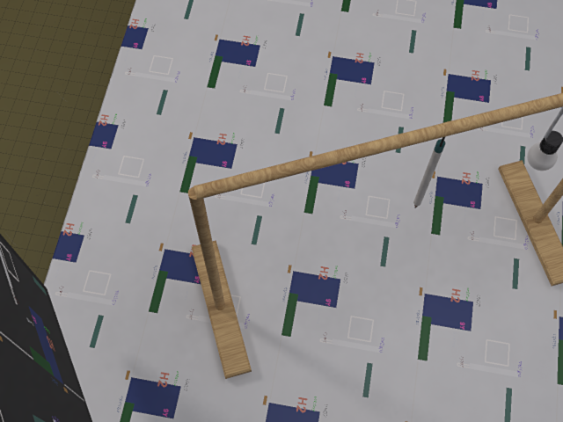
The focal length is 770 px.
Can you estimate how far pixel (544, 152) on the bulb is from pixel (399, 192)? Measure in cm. About 25.6 cm apart.
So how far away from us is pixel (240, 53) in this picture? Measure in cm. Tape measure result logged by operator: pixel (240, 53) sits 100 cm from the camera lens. 100 cm.
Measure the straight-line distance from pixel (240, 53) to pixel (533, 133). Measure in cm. Straight line: 38.5 cm.
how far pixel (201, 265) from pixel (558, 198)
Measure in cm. 39.7 cm
